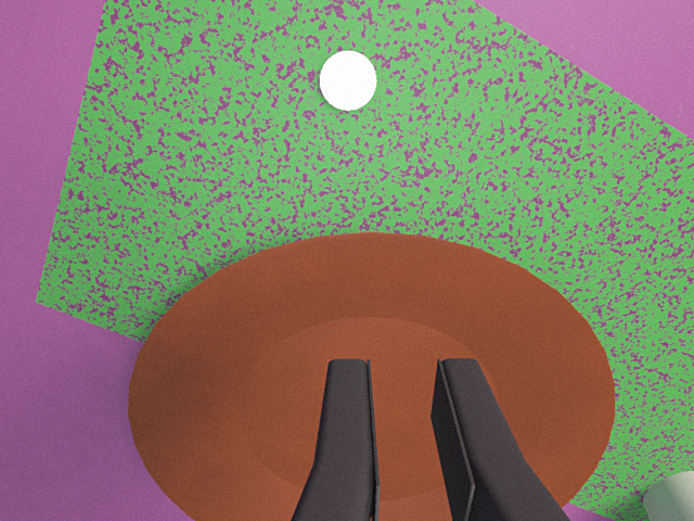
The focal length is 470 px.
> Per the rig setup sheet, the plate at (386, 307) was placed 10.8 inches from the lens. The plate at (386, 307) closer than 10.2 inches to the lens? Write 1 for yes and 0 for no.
0
